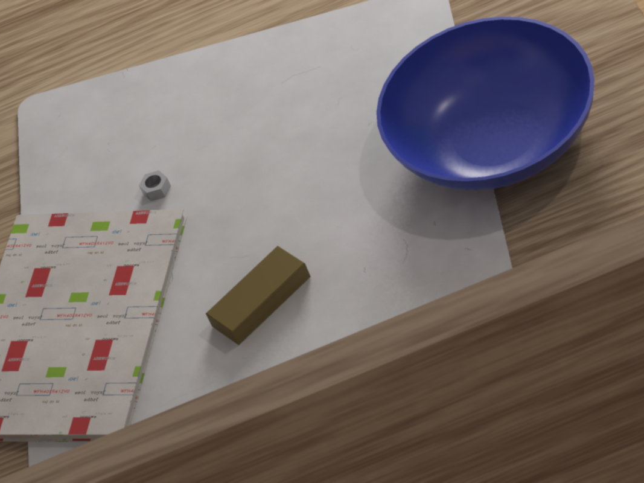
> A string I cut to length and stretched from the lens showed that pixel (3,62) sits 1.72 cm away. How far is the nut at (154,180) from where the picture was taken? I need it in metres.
approximately 1.58 m
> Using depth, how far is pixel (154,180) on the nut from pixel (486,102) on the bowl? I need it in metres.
approximately 0.26 m
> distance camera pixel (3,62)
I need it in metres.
That 1.72 cm doesn't fit this picture. I'd estimate 1.72 m.
